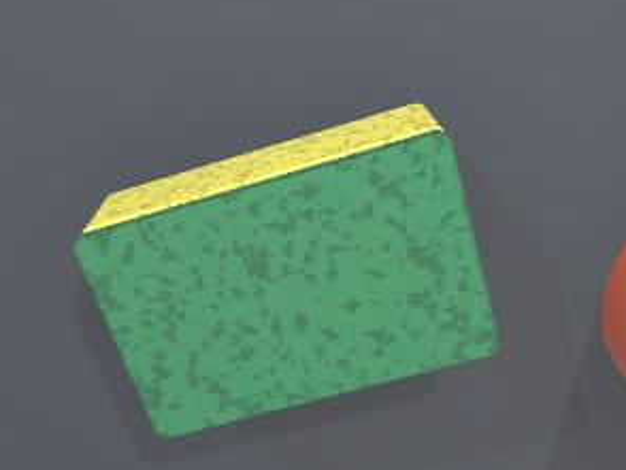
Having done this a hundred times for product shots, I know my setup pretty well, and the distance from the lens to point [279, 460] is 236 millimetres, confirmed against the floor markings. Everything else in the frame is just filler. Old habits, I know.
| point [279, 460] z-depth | 236 millimetres. |
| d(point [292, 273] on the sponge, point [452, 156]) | 45 millimetres. |
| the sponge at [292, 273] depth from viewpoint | 173 millimetres. |
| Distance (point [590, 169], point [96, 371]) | 152 millimetres. |
